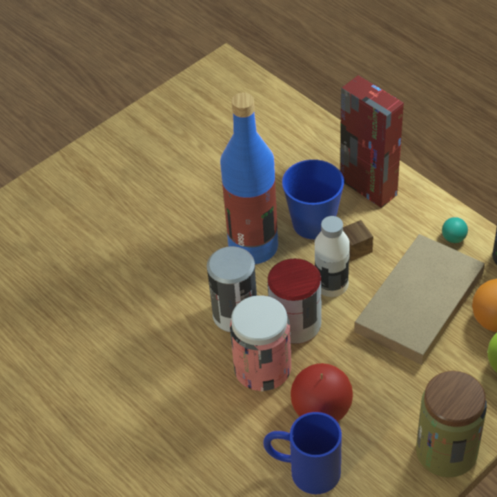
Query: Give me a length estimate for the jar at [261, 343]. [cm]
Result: It's about 14 centimetres long.
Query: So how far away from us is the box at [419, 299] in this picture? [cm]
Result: 172 centimetres.
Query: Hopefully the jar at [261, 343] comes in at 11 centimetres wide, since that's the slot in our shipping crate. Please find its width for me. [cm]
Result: Approximately 8 centimetres.
